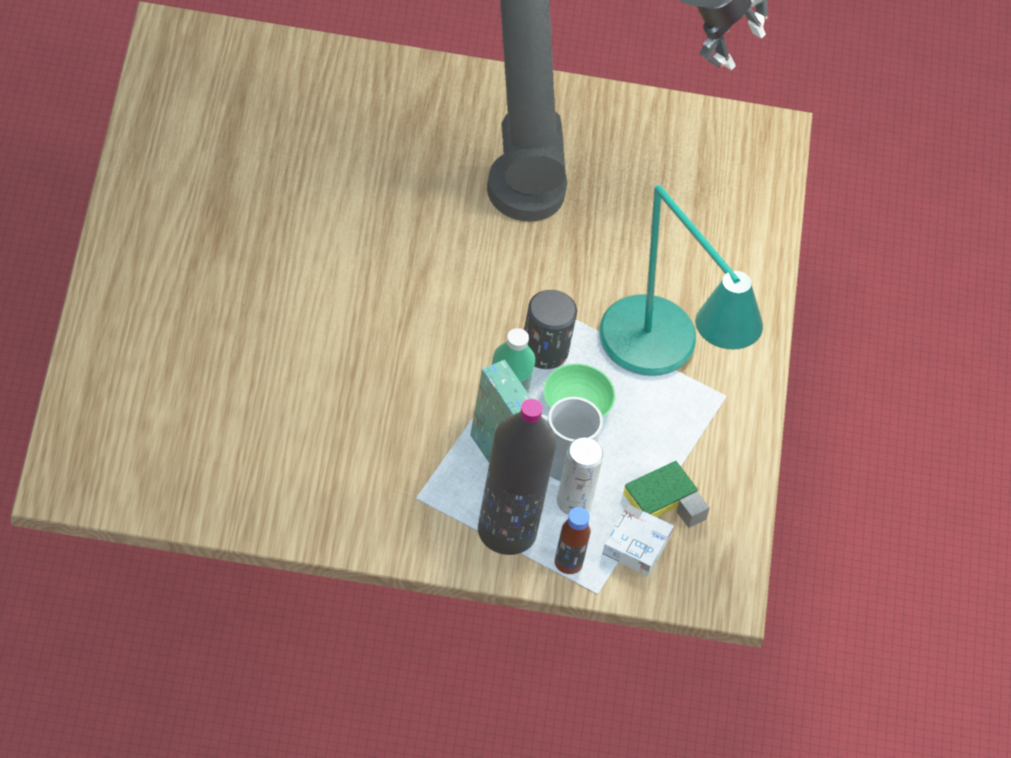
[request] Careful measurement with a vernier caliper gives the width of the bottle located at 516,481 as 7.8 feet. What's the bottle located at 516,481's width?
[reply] Roughly 0.3 feet. The 7.8 feet figure must have the wrong number or unit.
